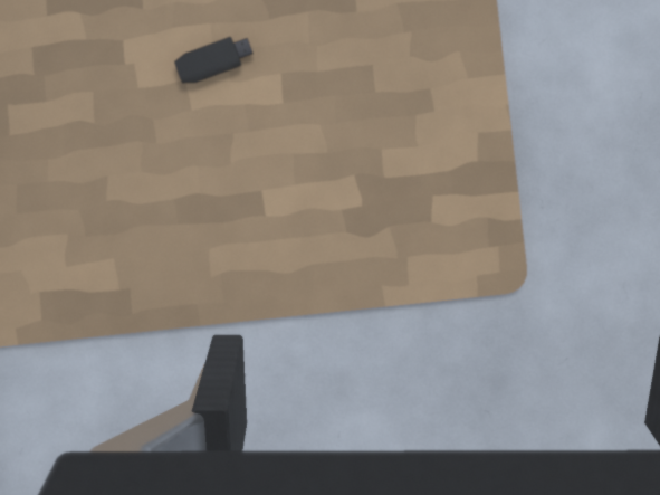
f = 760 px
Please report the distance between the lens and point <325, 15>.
About 361 mm.
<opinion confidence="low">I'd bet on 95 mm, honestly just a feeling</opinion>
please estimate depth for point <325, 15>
About 361 mm.
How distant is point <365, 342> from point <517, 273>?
About 78 mm.
